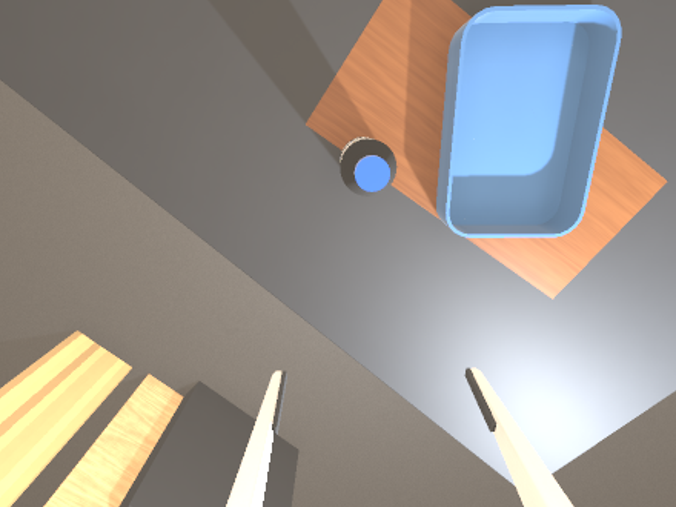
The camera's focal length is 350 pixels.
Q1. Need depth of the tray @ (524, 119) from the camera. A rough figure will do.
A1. 42cm

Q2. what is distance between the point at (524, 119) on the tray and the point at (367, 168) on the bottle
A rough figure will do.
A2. 26cm

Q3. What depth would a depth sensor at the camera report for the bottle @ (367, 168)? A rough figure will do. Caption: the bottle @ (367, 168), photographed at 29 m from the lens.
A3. Roughly 29cm. The 29 m figure must have the wrong number or unit.

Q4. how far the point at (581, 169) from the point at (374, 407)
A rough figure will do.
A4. 154cm

